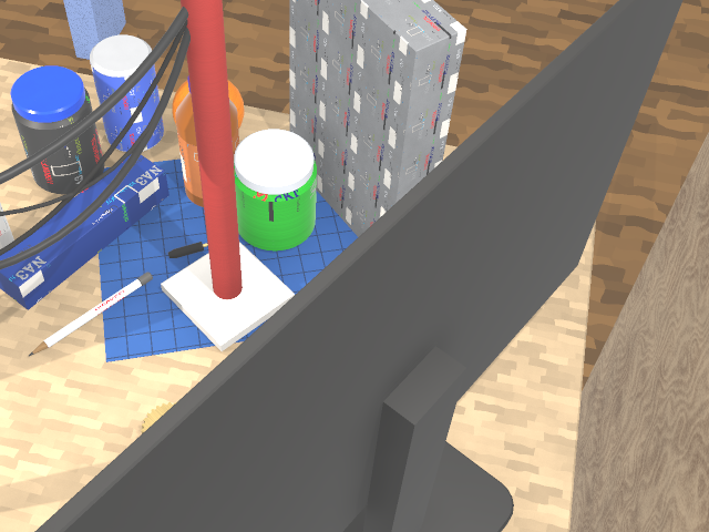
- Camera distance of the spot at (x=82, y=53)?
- About 2.373 m
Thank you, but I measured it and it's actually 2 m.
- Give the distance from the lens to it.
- 2 m
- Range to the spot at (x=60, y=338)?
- About 0.784 m
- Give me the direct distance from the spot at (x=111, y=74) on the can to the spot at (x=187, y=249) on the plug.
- About 0.168 m
